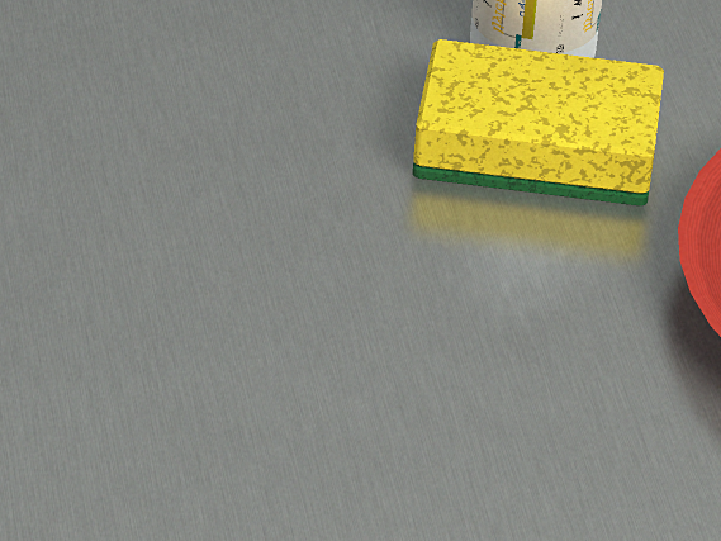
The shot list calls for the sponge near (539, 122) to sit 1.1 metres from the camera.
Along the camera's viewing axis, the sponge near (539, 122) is 1.4 metres out.
